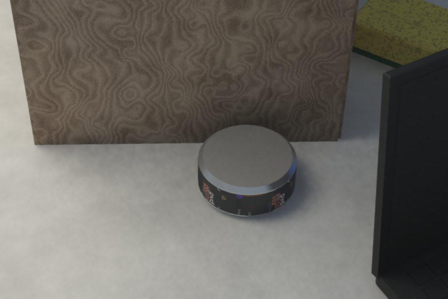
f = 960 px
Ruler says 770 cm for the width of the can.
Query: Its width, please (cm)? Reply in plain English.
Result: Roughly 8.3 cm. The 770 cm figure must have the wrong number or unit.
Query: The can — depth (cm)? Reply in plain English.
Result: Somewhere near 80.6 cm.
